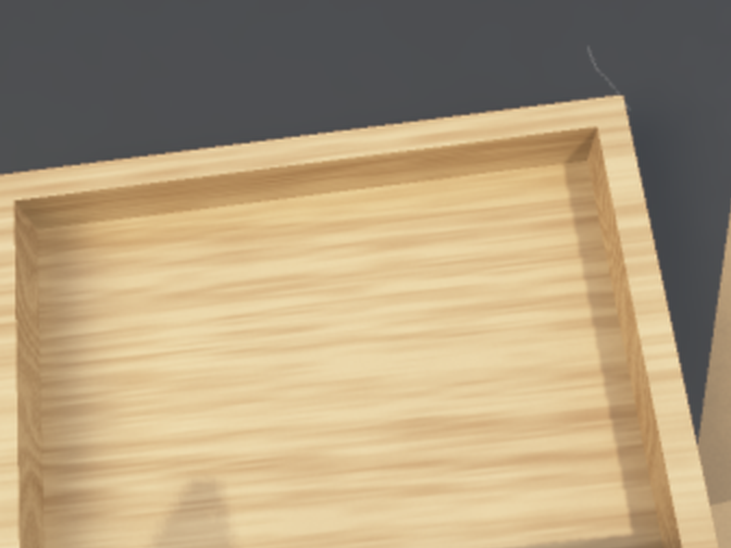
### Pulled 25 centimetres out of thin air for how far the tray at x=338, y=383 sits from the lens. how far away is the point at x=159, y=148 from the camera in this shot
approx. 31.7 centimetres

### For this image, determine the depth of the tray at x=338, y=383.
approx. 29.2 centimetres

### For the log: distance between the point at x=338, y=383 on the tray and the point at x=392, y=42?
approx. 9.2 centimetres

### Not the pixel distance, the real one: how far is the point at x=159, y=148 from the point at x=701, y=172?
approx. 13.4 centimetres

